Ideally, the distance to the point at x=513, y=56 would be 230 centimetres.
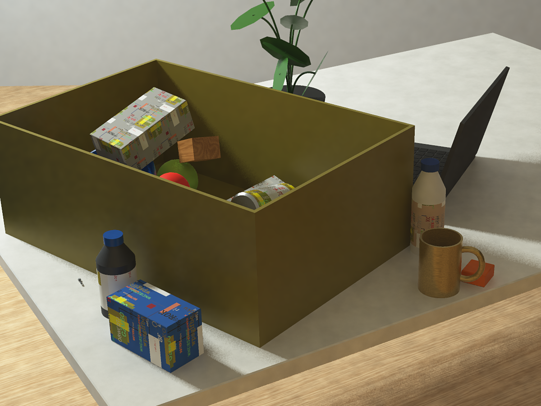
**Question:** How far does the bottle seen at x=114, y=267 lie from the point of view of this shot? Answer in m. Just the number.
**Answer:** 1.57

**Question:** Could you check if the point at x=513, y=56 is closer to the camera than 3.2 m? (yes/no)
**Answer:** Yes

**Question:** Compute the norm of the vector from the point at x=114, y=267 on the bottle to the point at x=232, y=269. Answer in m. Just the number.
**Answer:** 0.19

